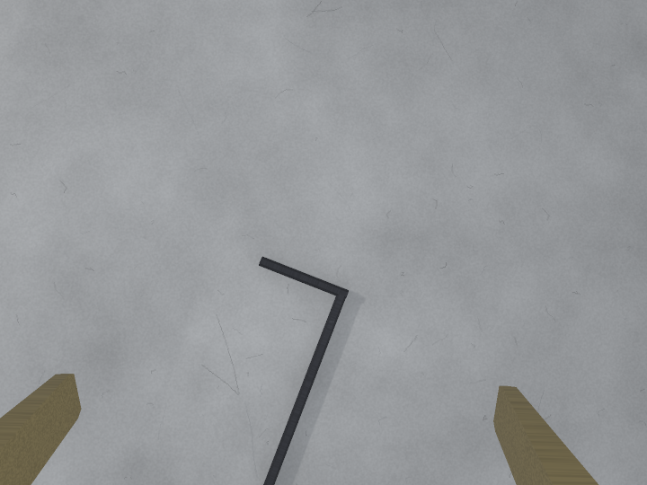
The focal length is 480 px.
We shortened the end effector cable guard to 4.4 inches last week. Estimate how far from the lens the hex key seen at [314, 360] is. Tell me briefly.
6.1 inches.
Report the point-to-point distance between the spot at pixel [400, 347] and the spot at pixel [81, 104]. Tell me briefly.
~5.3 inches
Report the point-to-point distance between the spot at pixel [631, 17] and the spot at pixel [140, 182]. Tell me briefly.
~7.2 inches
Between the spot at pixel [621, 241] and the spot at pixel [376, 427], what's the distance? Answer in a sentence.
They're about 4.2 inches apart.
